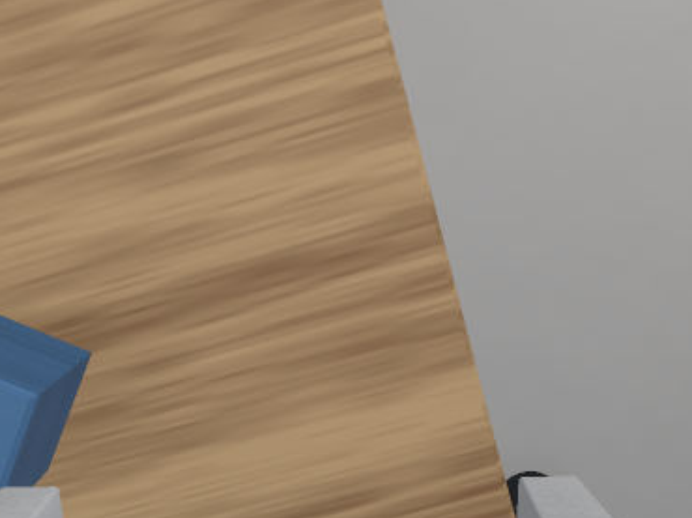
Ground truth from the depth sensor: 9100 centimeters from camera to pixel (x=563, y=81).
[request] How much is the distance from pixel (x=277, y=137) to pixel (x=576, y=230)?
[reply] 74.4 centimeters.
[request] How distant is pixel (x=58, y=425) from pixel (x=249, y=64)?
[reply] 11.6 centimeters.
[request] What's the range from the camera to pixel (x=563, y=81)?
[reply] 9100 centimeters can't be right. It looks like about 85.1 centimeters.
